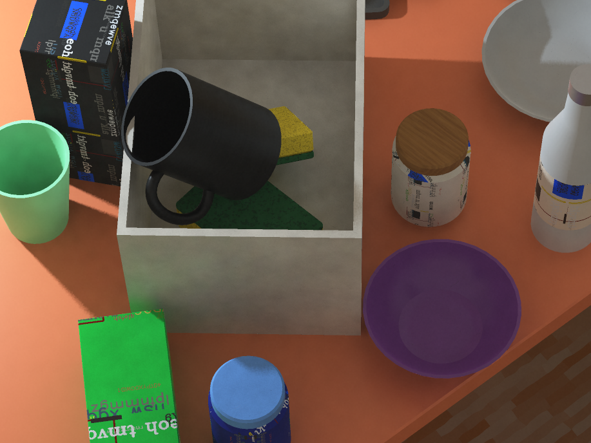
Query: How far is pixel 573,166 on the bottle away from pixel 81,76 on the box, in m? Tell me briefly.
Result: It's about 0.42 meters.
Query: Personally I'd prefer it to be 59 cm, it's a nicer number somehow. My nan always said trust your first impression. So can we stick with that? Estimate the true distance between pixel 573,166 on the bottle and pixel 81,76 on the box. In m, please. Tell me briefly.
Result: It's about 0.42 meters.
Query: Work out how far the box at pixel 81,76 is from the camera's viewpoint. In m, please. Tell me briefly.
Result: It's roughly 1.81 meters from the lens.
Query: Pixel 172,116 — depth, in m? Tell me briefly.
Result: The depth is 1.82 meters.
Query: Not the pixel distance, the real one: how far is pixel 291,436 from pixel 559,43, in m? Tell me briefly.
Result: About 0.48 meters apart.
